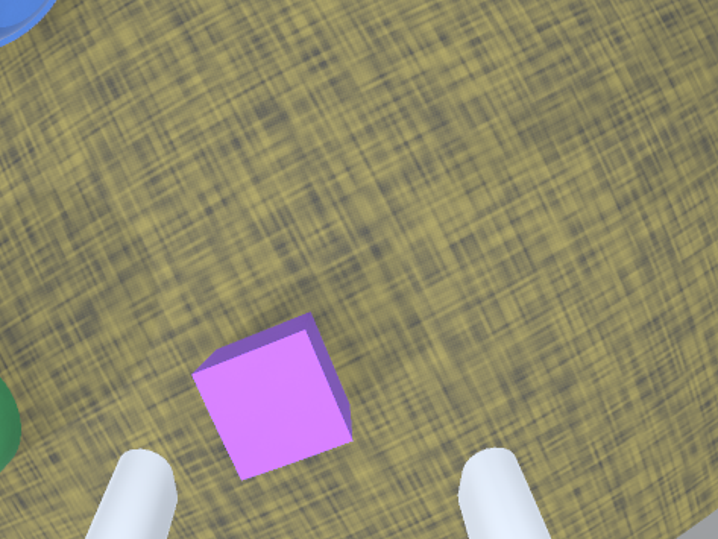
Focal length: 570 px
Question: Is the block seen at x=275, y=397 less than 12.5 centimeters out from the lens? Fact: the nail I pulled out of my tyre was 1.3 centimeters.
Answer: no

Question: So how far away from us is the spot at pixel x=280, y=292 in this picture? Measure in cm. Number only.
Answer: 21.3

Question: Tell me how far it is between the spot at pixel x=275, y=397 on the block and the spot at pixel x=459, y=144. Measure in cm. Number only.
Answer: 11.6

